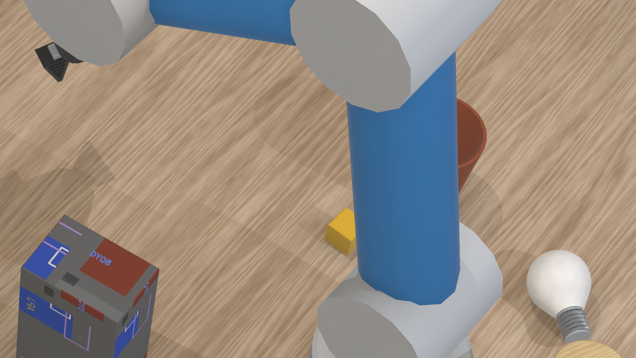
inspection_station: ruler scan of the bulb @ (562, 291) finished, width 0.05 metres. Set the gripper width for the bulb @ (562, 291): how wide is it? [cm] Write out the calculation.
Physical size ≈ 5.0 cm (from the question)
No estimate is needed, so the answer is 5.0 cm.
